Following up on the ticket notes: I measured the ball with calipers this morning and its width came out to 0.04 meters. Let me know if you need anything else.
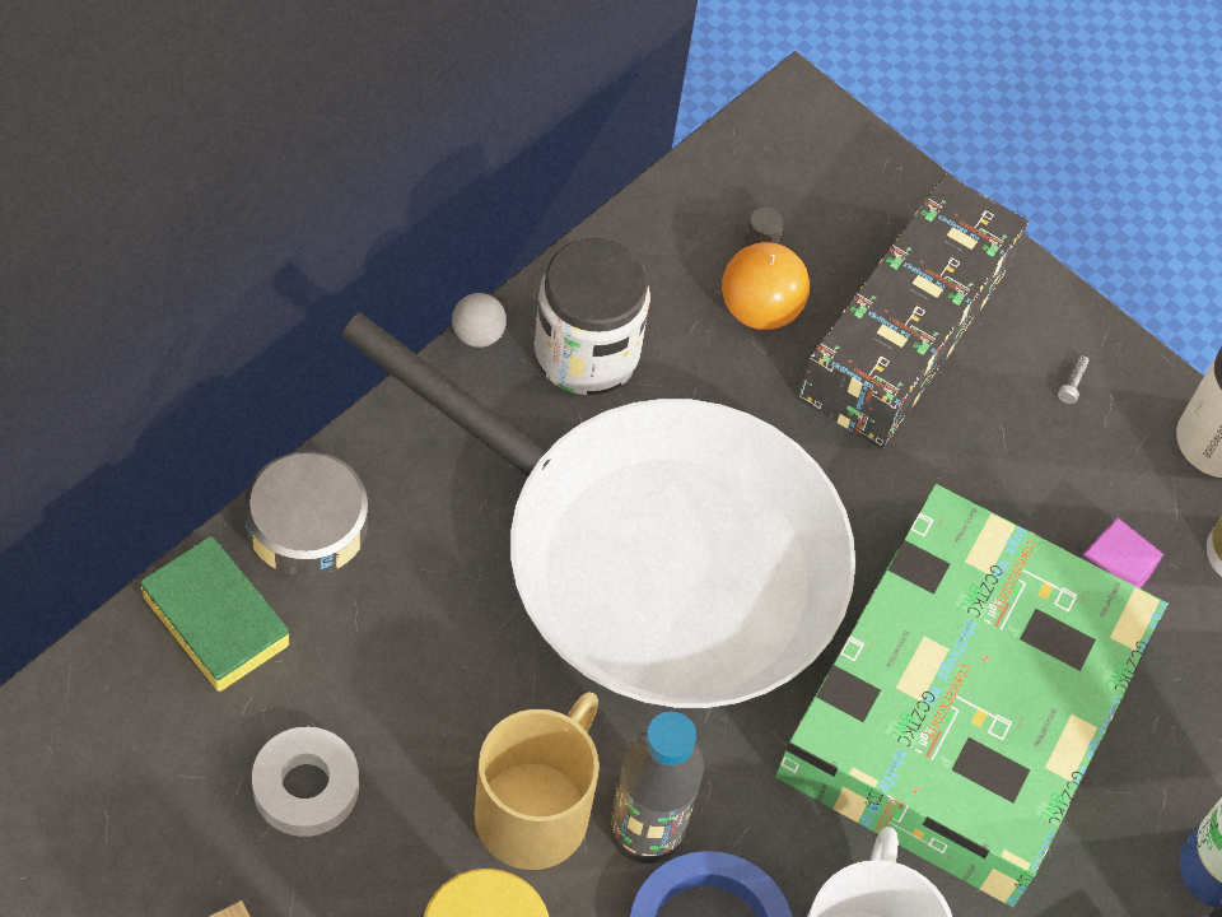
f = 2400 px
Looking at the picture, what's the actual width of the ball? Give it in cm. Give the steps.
True span ≈ 4.0 cm (given)
No estimate is needed, so the answer is 4.0 cm.
